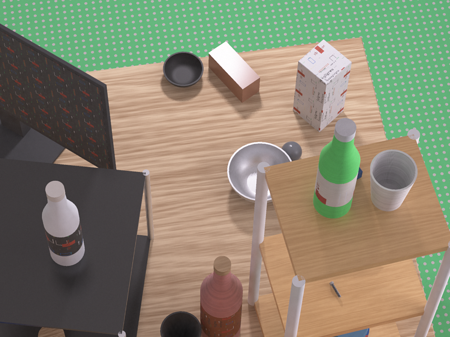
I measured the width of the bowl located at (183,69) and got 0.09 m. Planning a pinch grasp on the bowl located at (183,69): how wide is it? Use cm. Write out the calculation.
Physical span = 9.0 cm (given)
Answer: 9.0 cm
